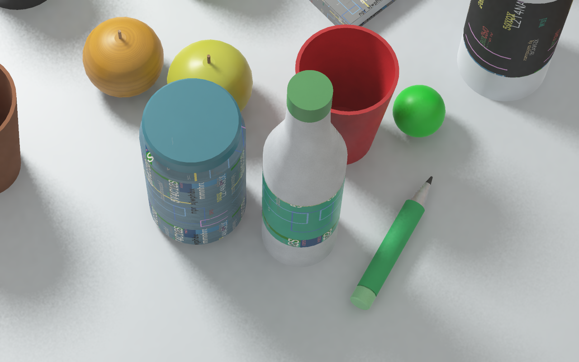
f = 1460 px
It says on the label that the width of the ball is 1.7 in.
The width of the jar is 3.1 in.
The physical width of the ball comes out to 1.7 in.
